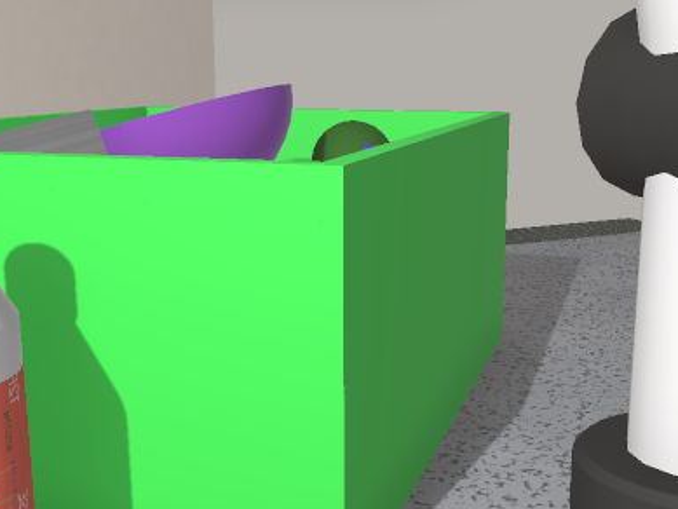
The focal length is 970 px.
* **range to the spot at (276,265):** 35.2 centimetres.
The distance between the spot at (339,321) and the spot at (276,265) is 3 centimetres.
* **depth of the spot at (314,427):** 35.5 centimetres.
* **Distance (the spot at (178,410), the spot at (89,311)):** 5.1 centimetres.
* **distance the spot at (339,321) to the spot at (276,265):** 3 centimetres.
